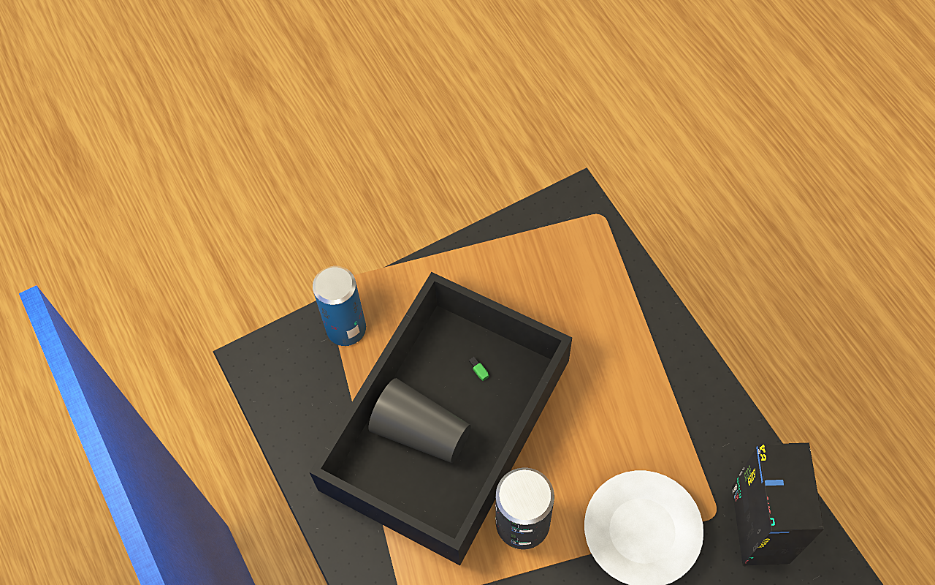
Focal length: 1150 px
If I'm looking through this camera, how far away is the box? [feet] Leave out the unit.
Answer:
4.1
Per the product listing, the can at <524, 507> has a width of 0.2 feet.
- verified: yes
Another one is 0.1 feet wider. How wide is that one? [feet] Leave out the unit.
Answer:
0.3
